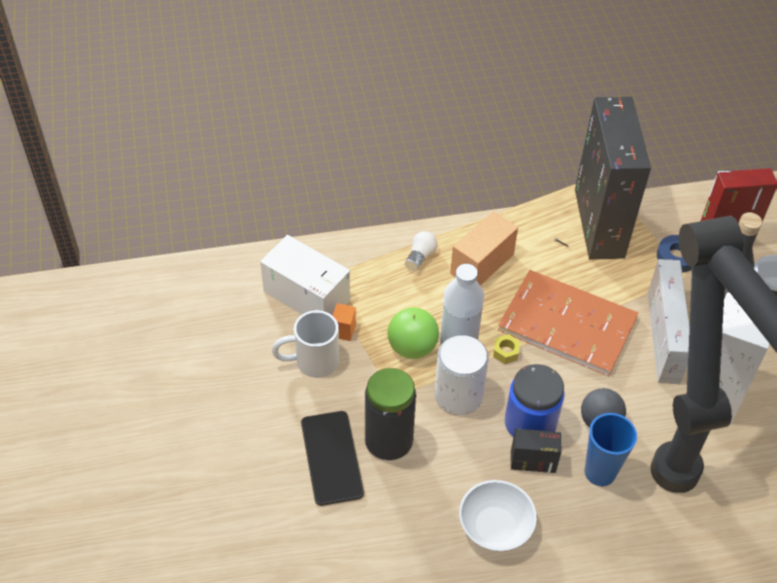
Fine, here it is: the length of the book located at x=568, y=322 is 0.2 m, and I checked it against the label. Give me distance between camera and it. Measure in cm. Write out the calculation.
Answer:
Real size ~ 20.0 cm (given)
Endpoints: (513, 298), (623, 344)
Apparent size = sqrt((623 - 513)**2 + (344 - 298)**2) = 119 px
Focal length ~ 1110 px
Depth = focal length * real size / apparent size = 1110 * 20.0 / 119 = 186.6 cm
